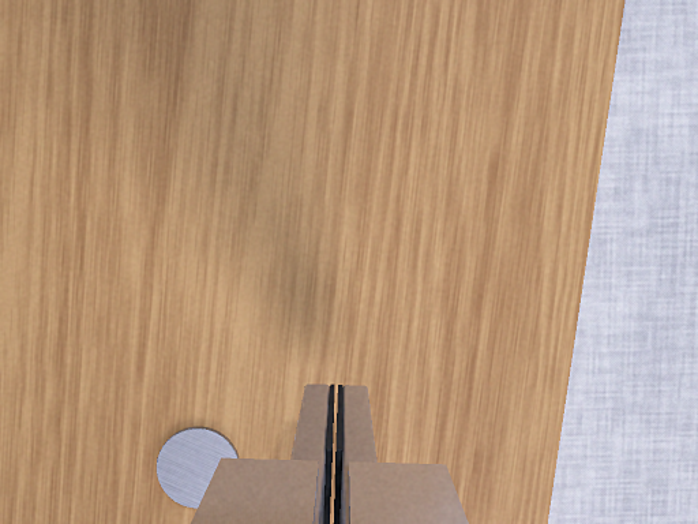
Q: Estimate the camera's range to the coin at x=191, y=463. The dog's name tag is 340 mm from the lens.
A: 164 mm
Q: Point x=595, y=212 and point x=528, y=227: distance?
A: 21 mm
